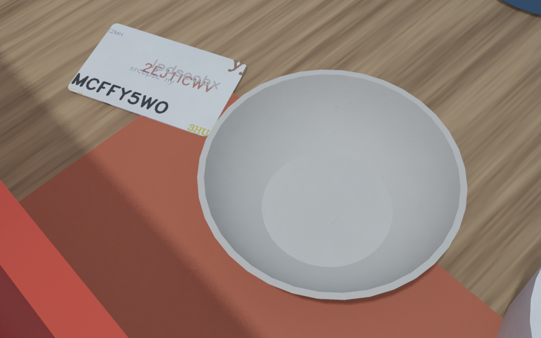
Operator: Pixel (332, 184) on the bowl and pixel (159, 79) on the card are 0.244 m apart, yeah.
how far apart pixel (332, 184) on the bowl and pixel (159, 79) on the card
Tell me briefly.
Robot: 0.244 m
